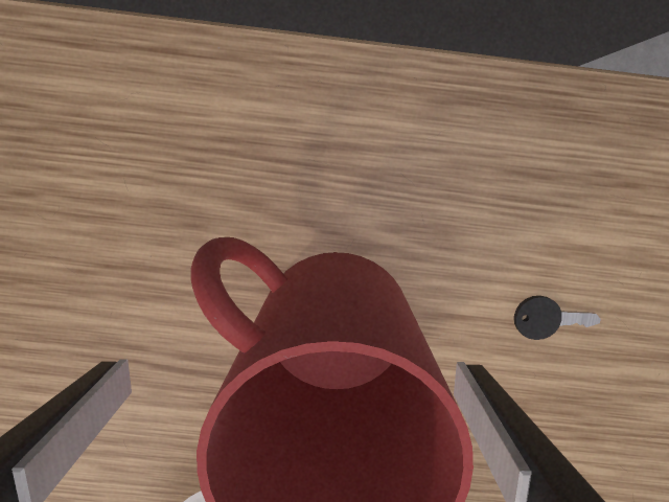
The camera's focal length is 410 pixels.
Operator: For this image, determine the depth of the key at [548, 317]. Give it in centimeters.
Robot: 22.9
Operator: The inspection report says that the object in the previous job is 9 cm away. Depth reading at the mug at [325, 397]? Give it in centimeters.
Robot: 23
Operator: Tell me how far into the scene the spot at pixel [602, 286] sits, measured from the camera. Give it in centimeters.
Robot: 22.8
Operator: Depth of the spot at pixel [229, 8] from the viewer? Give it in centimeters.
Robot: 81.3
